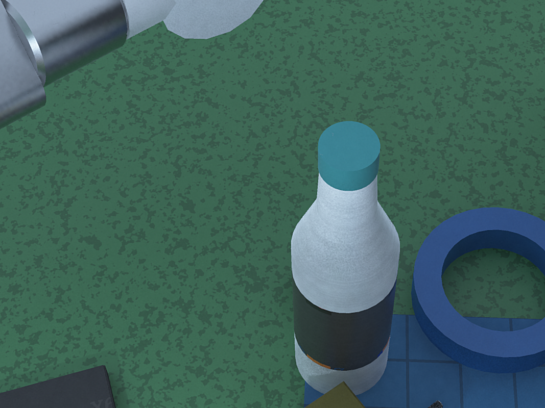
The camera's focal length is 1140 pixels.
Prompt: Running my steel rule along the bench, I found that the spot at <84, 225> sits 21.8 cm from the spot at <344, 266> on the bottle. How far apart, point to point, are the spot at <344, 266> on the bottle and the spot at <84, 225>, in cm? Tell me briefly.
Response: From what you told me, 21.8 cm.

